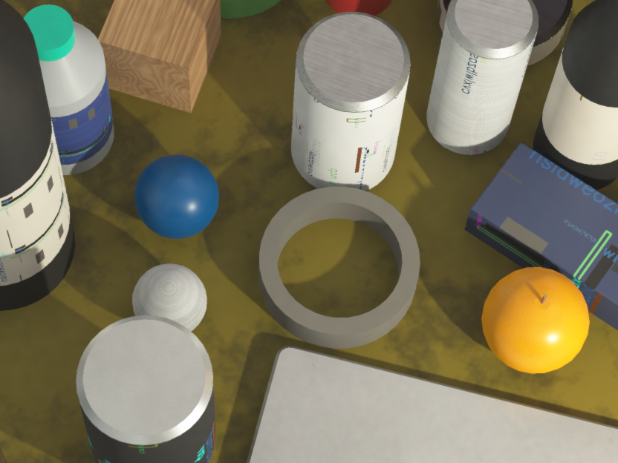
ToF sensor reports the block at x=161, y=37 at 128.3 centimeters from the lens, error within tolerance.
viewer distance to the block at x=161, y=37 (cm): 128.3
